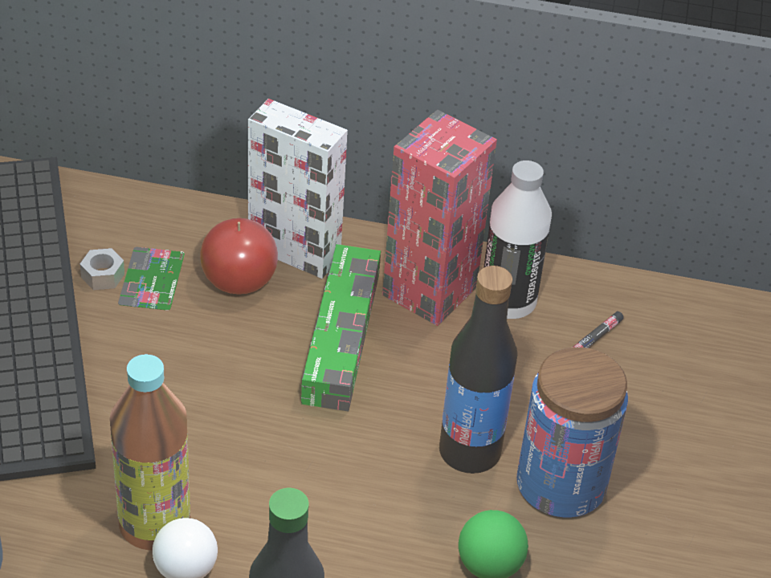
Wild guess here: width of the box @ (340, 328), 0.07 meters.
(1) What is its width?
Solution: 0.05 meters
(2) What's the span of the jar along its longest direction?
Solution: 0.16 meters
